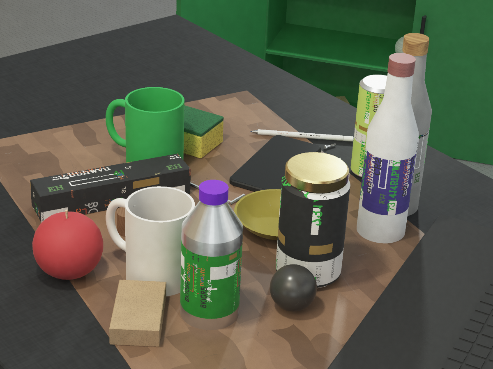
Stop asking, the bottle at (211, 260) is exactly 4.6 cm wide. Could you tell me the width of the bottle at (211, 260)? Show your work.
Actual size: about 4.6 cm (given)
Answer: 4.6 cm
